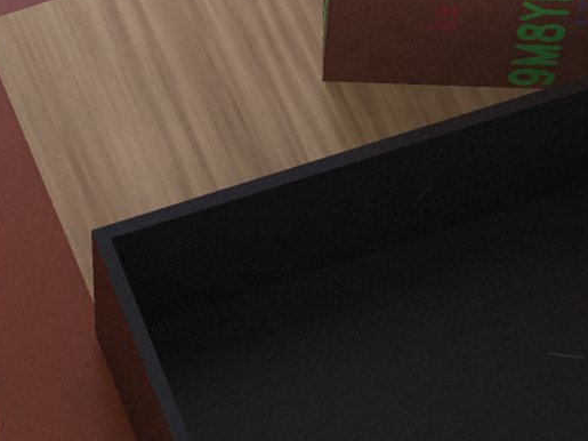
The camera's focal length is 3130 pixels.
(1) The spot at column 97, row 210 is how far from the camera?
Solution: 91.6 cm
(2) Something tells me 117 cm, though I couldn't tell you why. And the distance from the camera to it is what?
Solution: 91.6 cm
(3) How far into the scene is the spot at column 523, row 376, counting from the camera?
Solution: 89.3 cm
